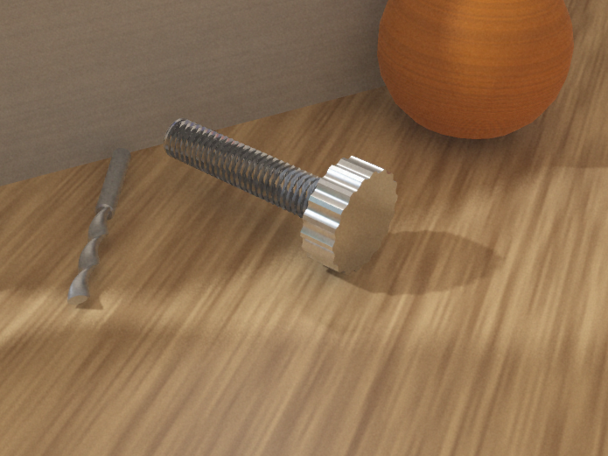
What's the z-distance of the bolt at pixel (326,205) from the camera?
36.7 centimetres
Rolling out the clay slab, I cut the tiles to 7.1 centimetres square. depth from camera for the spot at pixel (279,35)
46 centimetres
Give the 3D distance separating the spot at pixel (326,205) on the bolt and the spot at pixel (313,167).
8.1 centimetres
